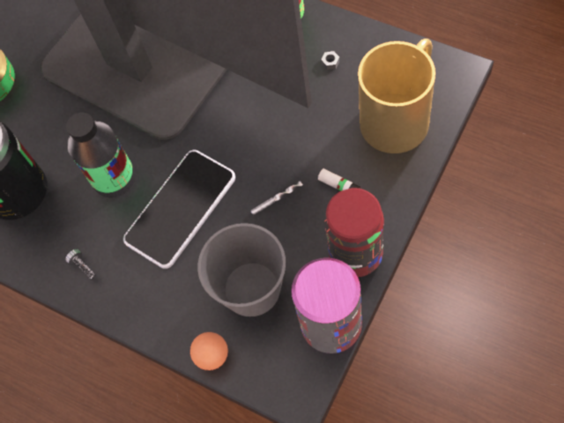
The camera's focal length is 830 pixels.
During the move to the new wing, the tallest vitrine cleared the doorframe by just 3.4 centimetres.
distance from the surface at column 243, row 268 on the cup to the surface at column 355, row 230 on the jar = 16.9 centimetres
